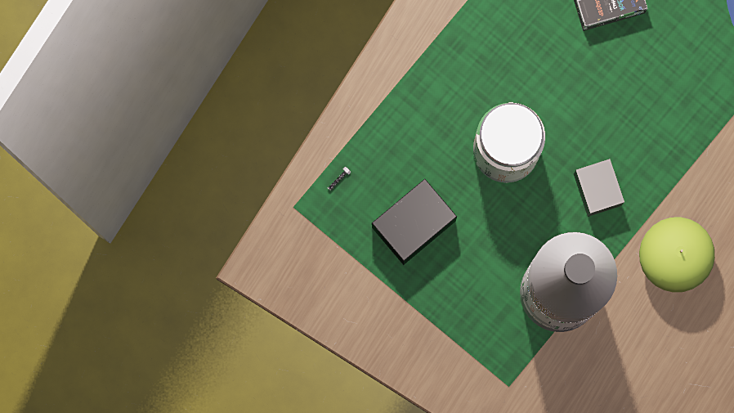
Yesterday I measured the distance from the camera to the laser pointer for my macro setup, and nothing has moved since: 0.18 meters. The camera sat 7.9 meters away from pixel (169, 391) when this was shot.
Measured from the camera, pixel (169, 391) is 7.9 meters away.
